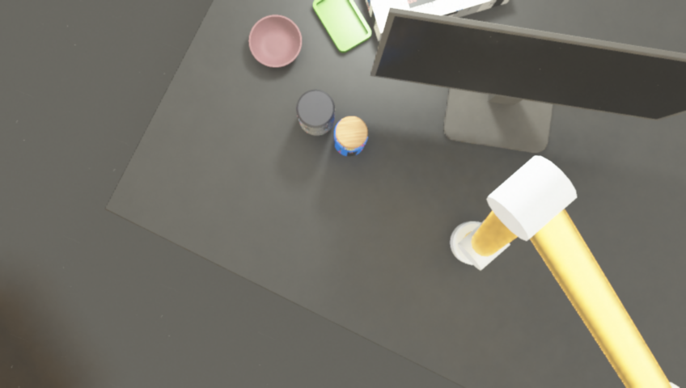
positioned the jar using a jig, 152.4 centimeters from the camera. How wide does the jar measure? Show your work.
Distance from the camera = 152.4 cm (from the question)
Endpoints: (334, 136), (367, 136)
Span in the image = 367 - 334 = 33 px
Focal length ~ 590 px
True span = distance from the camera * span in the image / focal length = 152.4 * 33 / 590 = 8.5 cm
